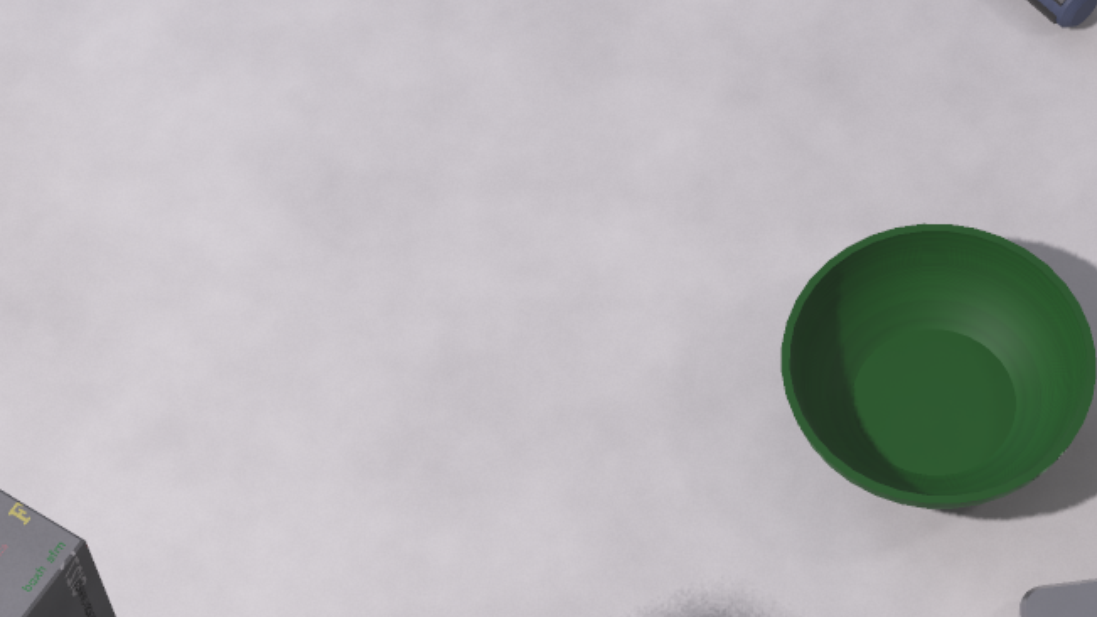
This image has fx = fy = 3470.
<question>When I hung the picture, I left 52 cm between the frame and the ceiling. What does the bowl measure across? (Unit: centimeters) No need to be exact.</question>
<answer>11 cm.</answer>
